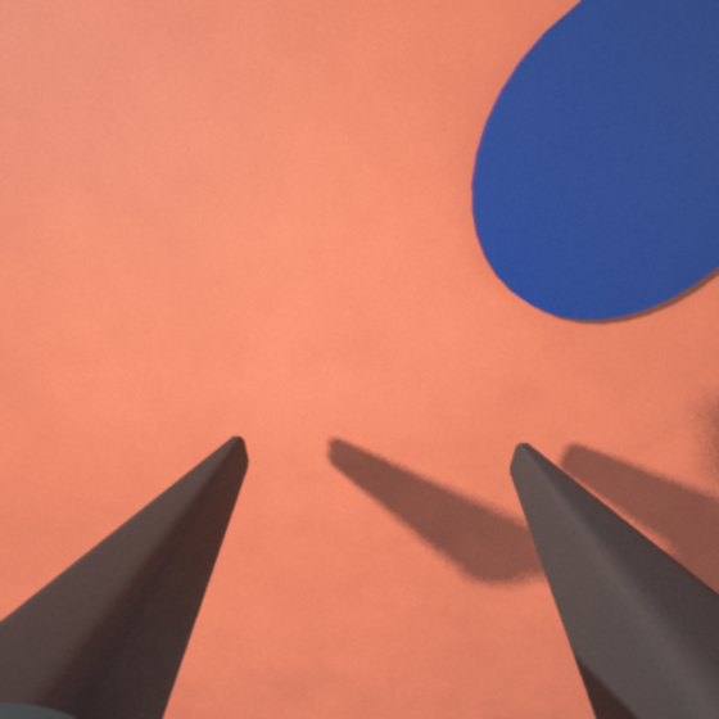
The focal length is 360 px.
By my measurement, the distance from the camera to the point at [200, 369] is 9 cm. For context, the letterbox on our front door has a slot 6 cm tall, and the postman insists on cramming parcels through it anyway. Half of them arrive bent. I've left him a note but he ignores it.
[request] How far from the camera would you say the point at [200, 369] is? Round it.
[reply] 9 cm
